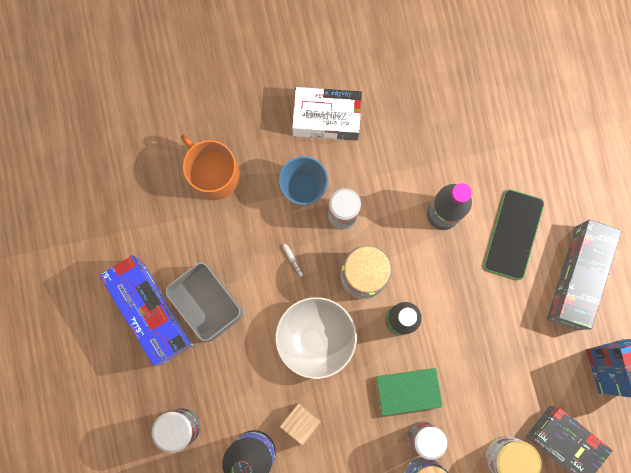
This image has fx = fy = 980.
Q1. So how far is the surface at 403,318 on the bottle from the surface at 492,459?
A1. Close to 1 ft.

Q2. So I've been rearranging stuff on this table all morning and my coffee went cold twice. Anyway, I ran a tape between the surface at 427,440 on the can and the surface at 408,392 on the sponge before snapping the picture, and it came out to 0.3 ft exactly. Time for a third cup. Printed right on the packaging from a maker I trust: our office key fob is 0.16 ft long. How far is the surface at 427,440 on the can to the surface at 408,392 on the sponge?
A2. The stated value is 0.3 ft.

